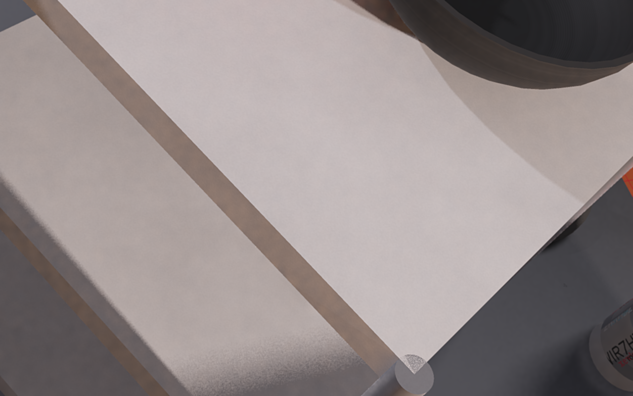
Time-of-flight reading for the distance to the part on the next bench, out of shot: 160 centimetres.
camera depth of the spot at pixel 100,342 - 62.3 centimetres
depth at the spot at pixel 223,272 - 50.6 centimetres
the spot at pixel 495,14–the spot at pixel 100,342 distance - 31.5 centimetres
